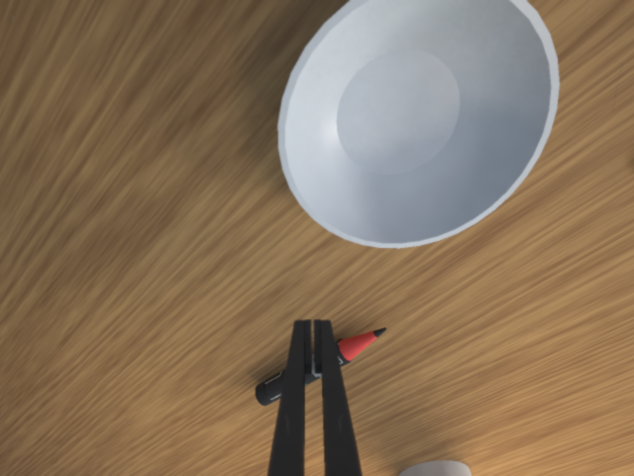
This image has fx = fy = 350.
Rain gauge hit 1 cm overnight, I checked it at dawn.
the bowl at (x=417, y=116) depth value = 17 cm.
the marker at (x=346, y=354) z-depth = 26 cm.
